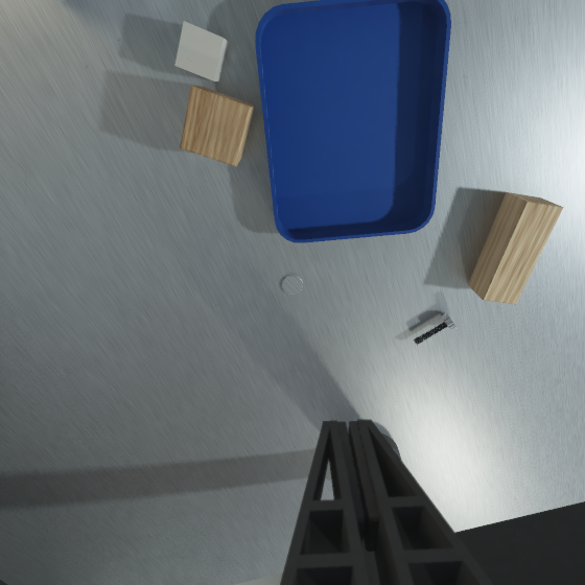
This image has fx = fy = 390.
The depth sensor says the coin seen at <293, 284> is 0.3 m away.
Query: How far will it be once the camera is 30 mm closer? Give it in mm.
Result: 270
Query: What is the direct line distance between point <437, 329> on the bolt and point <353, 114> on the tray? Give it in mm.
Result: 178
